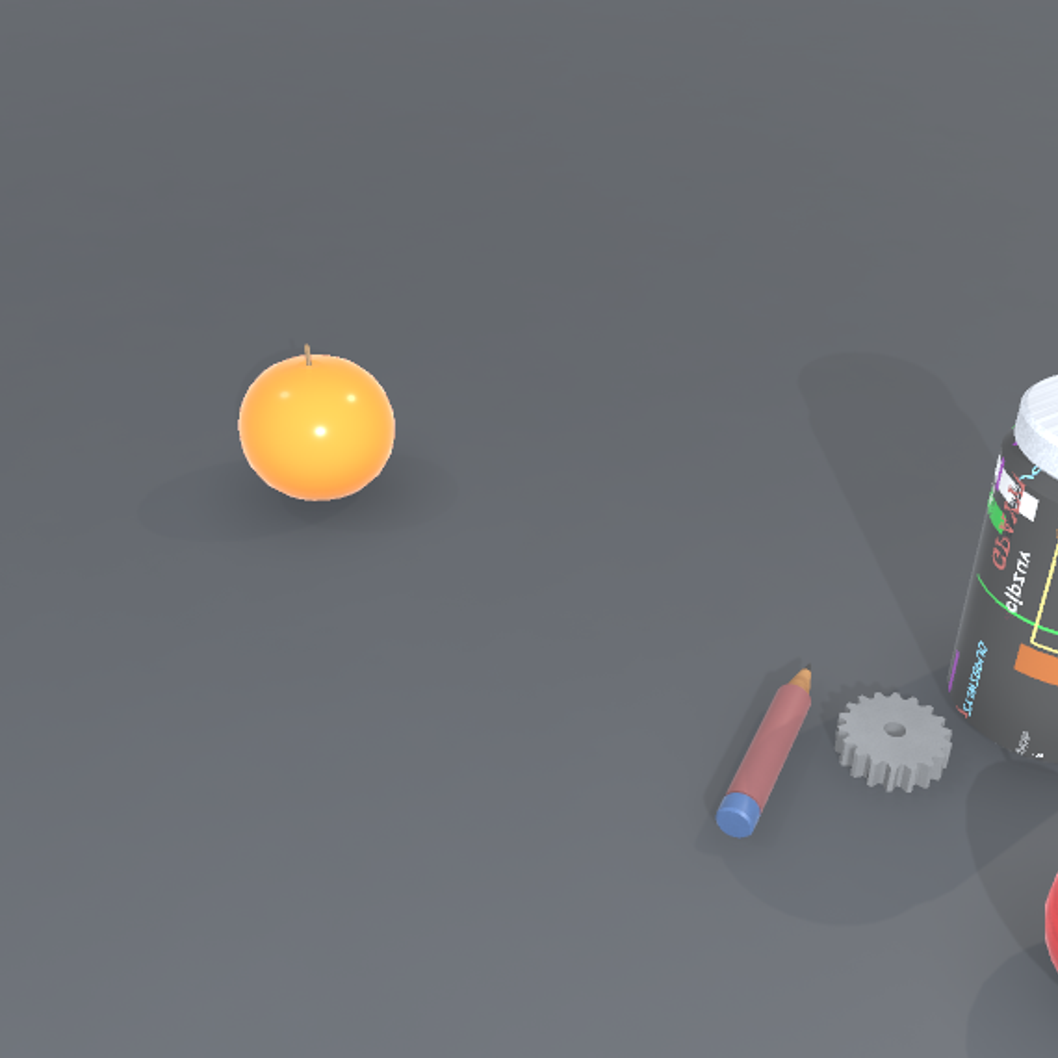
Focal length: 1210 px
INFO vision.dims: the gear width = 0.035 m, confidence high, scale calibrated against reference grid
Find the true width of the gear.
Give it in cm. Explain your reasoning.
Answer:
Physical span ≈ 3.5 cm (as stated)
There's nothing to calculate: the width is 3.5 cm.
